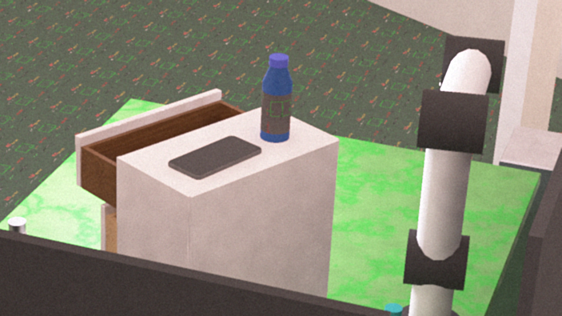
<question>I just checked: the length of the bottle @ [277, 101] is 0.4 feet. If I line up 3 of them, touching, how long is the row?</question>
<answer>1.2 feet</answer>
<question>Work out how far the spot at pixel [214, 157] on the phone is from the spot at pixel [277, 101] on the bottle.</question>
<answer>0.4 feet</answer>
